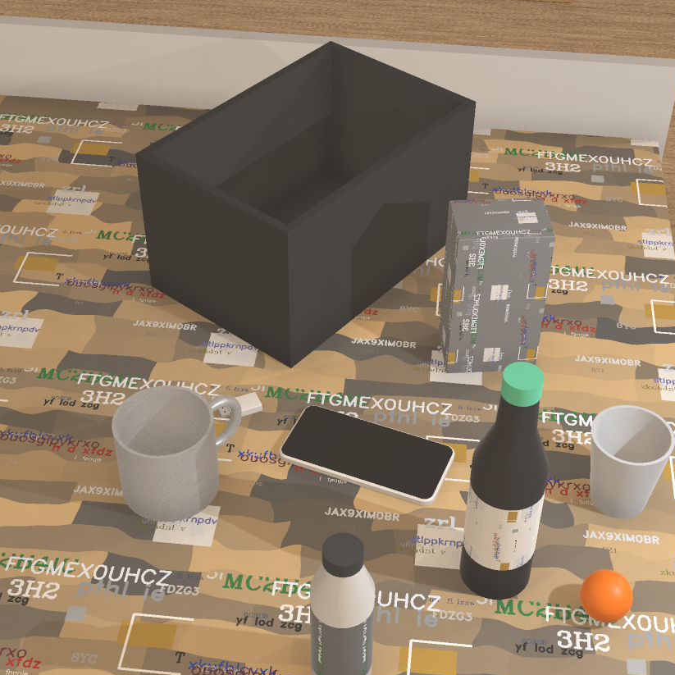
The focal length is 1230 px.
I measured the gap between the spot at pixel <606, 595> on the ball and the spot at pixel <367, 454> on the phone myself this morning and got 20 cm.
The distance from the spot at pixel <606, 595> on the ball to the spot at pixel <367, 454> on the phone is 20 cm.
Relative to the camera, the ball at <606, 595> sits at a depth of 75.4 cm.
